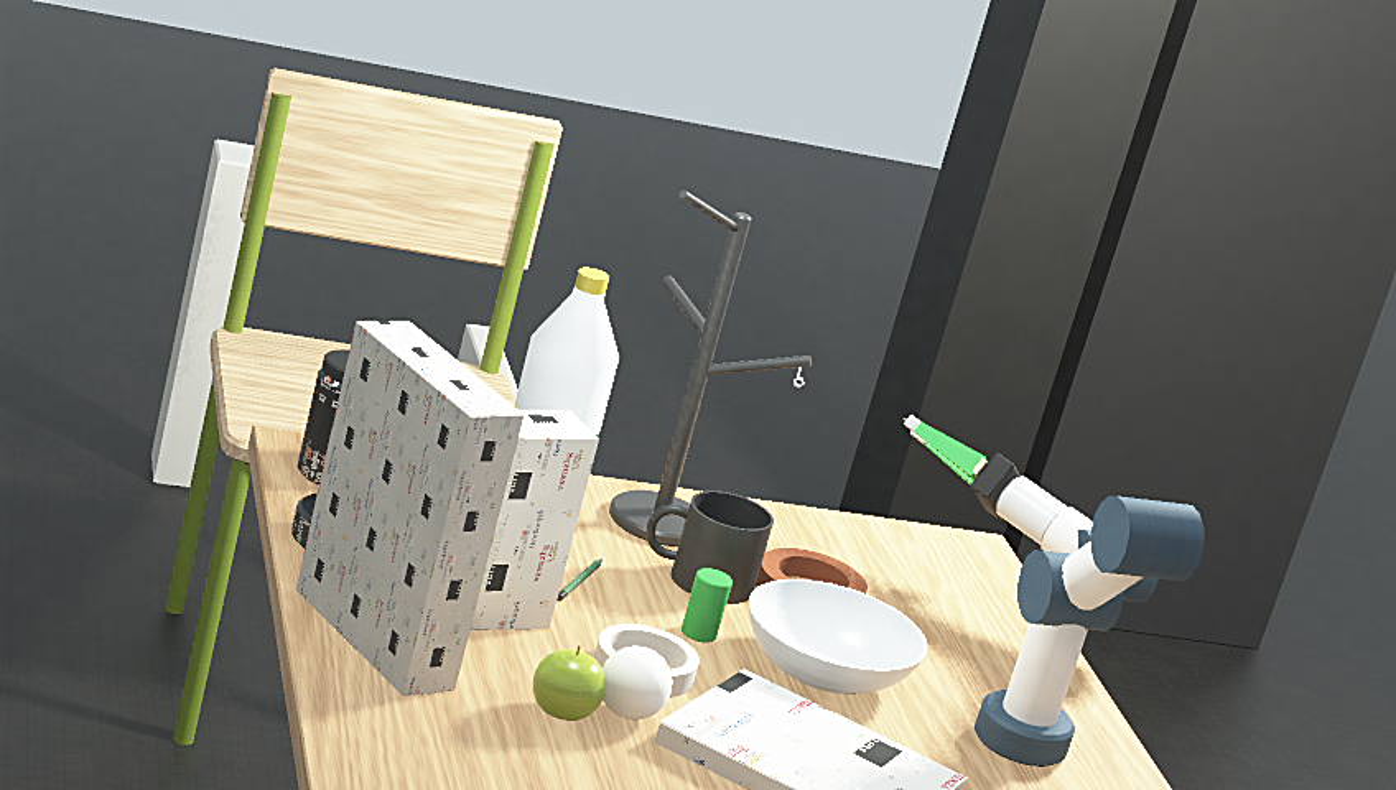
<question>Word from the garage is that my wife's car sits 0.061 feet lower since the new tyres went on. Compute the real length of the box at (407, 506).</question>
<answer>1 foot</answer>
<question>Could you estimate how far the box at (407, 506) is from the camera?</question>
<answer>8.3 feet</answer>
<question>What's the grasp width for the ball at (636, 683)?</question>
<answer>0.2 feet</answer>
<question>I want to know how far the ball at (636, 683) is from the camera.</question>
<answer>8.4 feet</answer>
